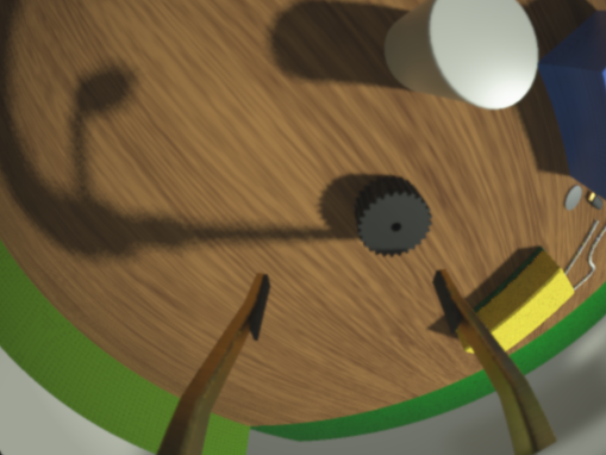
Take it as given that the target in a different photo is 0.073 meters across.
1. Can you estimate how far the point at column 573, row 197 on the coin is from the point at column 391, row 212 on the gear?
0.176 meters
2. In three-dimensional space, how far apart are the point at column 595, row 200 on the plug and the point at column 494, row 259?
0.124 meters
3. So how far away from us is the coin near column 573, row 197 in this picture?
0.12 meters
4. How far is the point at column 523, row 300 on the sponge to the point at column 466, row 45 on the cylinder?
0.203 meters
